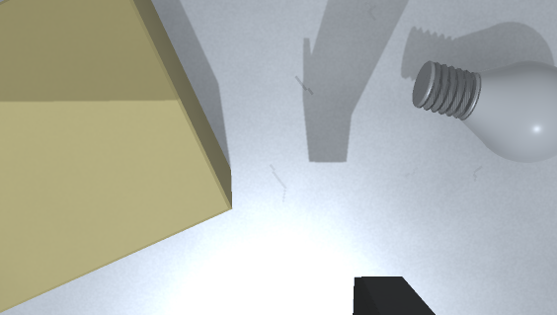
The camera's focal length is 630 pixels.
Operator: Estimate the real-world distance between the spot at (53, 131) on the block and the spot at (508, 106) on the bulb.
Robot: Between the spot at (53, 131) on the block and the spot at (508, 106) on the bulb, the distance is 10 centimetres.
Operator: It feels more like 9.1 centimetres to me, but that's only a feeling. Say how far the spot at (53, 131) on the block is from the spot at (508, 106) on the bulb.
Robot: A straight line from the spot at (53, 131) on the block to the spot at (508, 106) on the bulb would be 10 centimetres long.
